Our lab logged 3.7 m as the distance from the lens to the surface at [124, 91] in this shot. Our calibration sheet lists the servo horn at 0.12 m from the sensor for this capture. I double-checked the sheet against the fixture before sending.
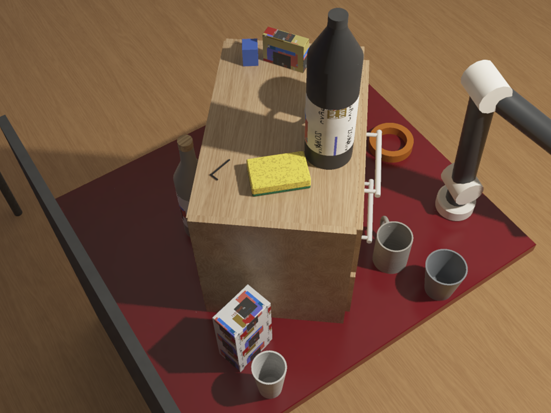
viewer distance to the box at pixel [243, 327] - 1.731 m
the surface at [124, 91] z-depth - 3.7 m
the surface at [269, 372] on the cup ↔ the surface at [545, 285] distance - 1.636 m
